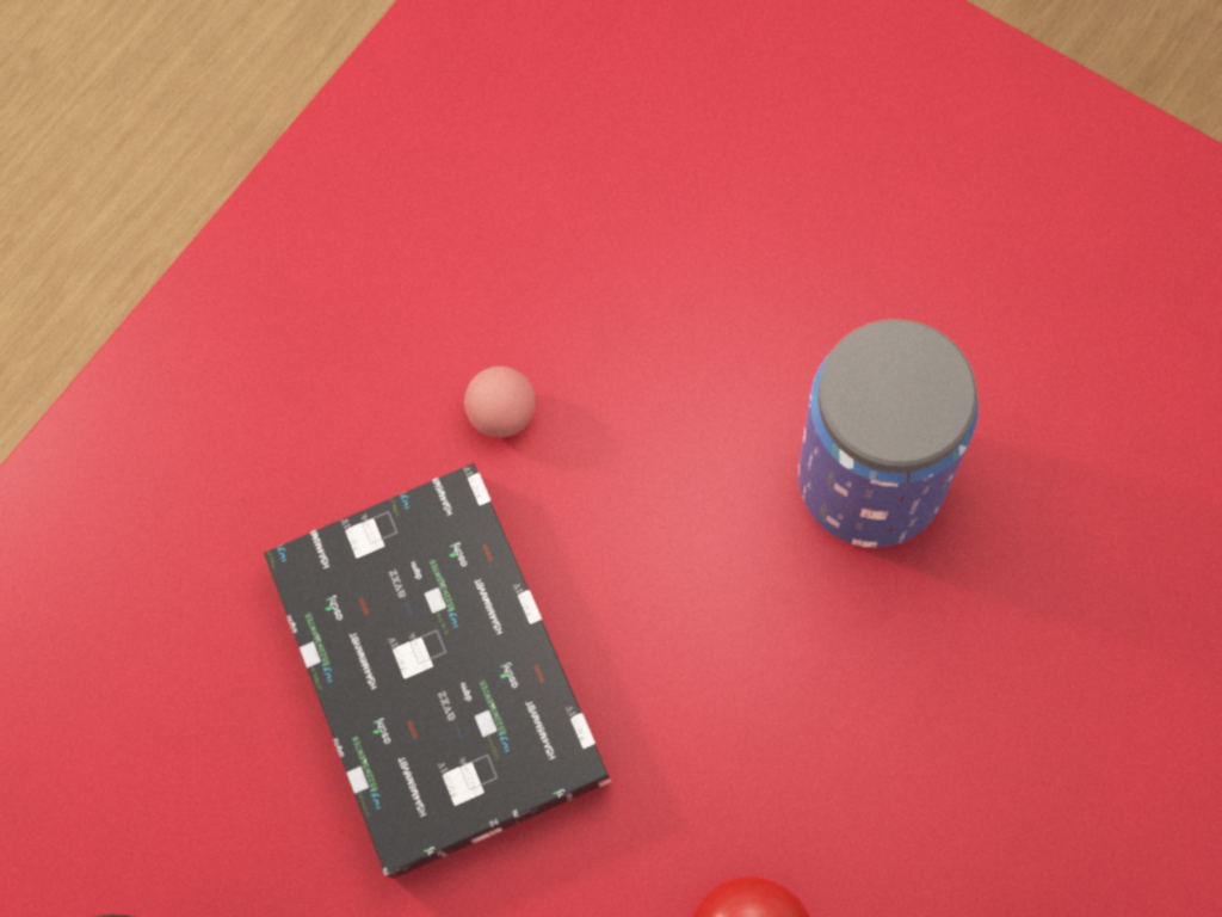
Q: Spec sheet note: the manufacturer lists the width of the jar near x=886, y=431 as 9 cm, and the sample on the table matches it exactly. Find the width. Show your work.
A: Physical span ≈ 9.0 cm (given)
So the width is 9.0 cm.
